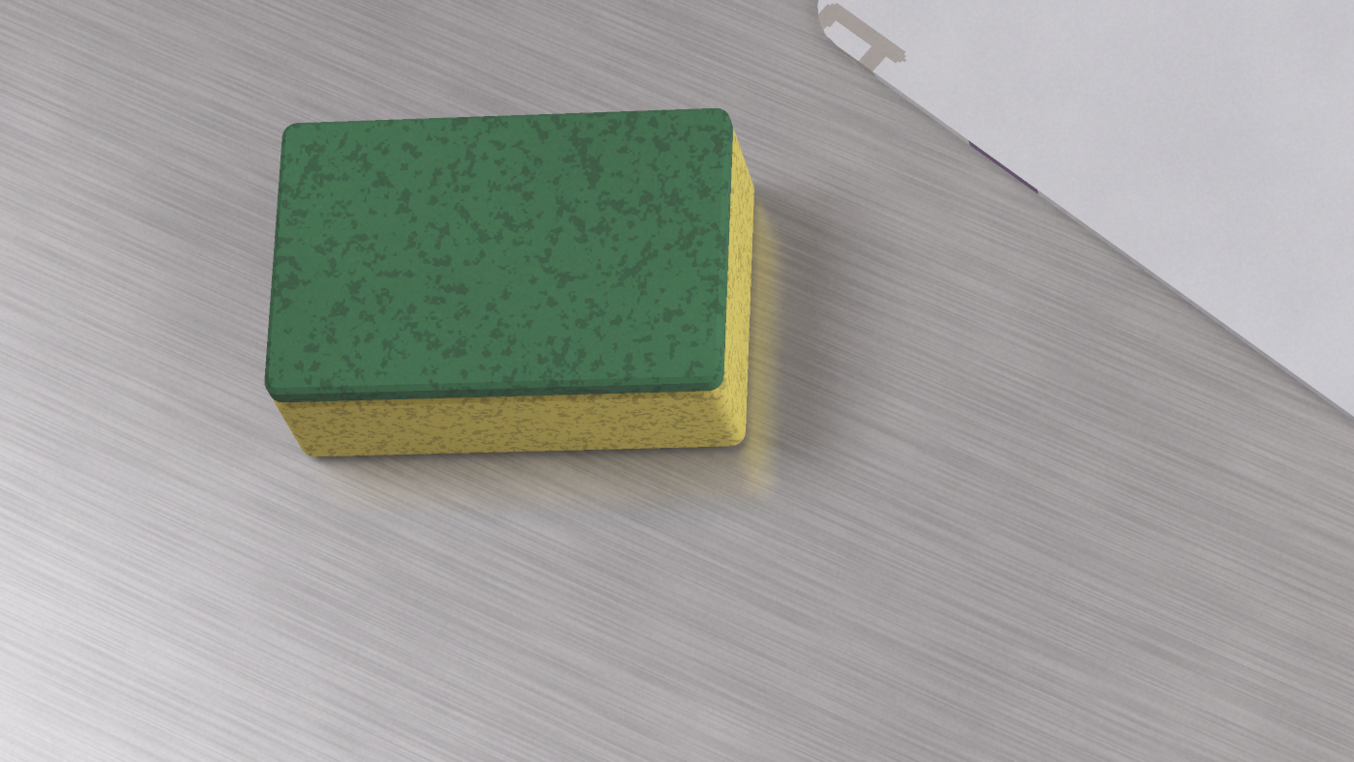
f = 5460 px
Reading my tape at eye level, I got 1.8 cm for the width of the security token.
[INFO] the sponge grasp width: 7 cm
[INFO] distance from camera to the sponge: 106 cm
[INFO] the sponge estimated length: 9 cm
